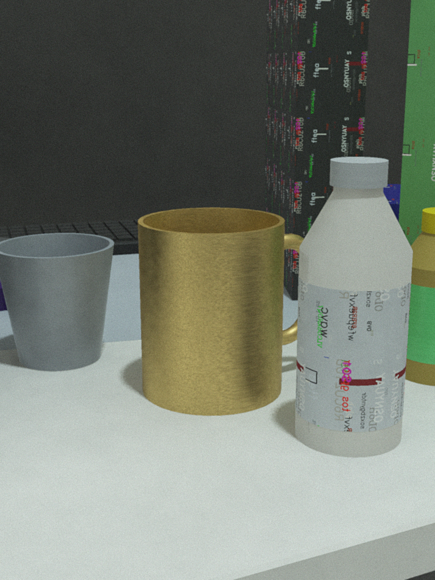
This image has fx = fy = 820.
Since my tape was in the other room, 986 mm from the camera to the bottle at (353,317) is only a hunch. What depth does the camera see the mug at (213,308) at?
479 mm.

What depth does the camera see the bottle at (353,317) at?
423 mm.

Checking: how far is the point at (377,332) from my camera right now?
426 mm.

